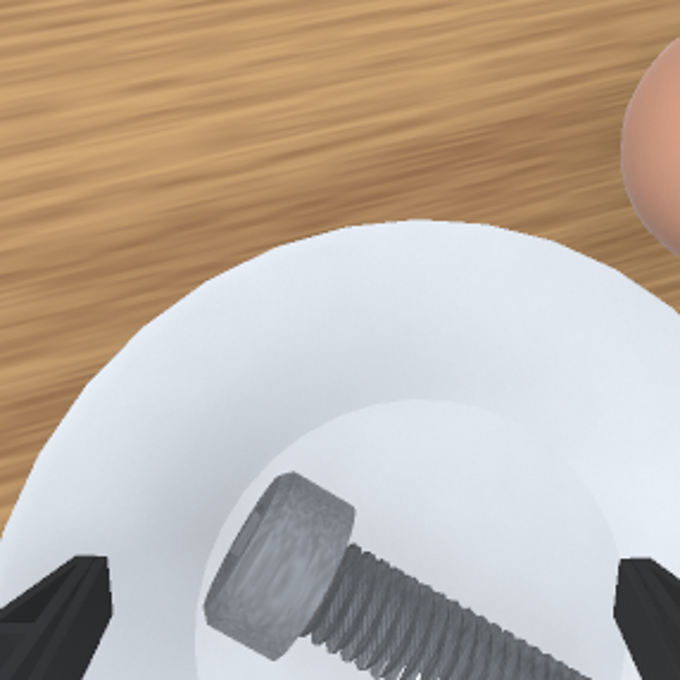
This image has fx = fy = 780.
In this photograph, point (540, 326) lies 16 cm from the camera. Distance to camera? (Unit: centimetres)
16
